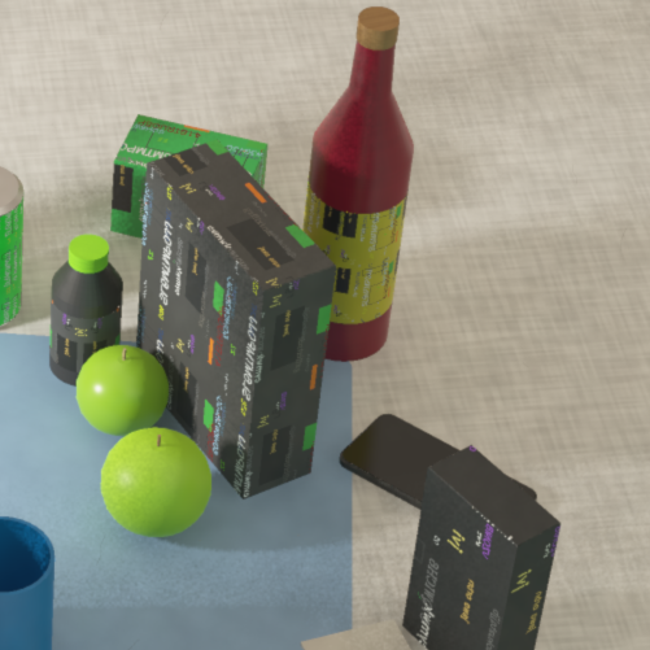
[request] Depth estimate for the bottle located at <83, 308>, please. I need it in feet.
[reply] about 7.2 ft
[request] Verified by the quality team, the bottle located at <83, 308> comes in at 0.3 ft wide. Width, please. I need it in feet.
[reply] 0.3 ft
